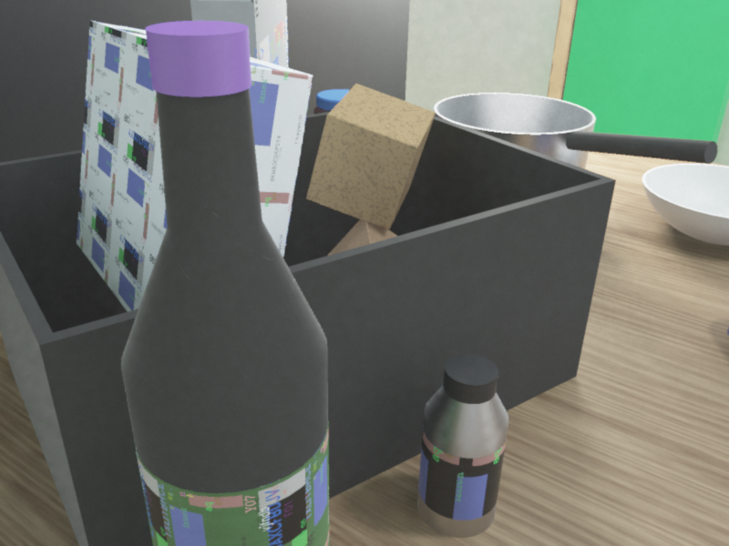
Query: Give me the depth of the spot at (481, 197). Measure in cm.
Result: 58.7
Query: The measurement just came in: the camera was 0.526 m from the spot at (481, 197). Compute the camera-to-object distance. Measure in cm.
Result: 52.6
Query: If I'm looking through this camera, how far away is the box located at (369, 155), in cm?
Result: 45.1
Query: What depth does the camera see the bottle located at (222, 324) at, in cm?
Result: 19.8
